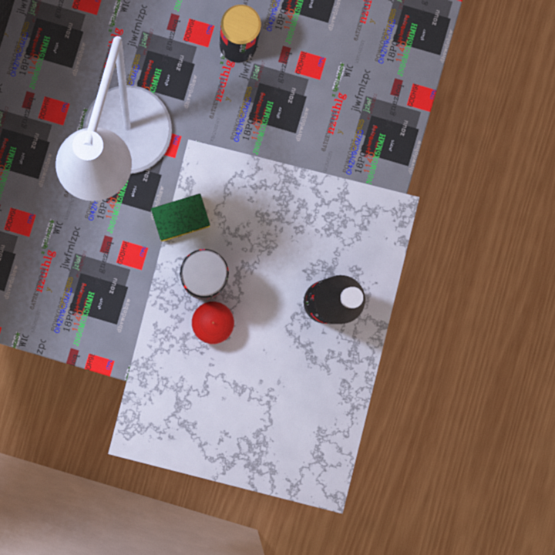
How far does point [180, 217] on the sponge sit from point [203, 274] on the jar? Approx. 0.16 m
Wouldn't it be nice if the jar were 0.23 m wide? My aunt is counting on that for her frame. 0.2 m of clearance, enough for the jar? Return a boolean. True
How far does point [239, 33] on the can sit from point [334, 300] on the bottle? Approx. 0.47 m
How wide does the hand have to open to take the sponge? Approx. 0.06 m
